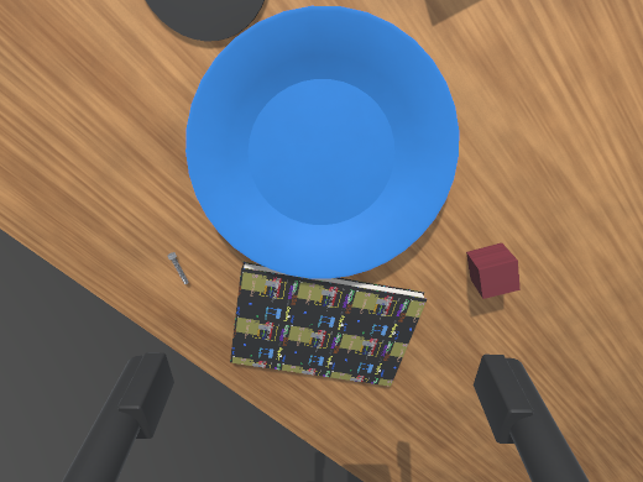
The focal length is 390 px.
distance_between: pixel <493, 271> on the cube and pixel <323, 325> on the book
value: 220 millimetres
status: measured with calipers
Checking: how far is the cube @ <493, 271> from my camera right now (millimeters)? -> 444 millimetres
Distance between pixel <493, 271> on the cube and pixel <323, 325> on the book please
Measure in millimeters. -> 220 millimetres
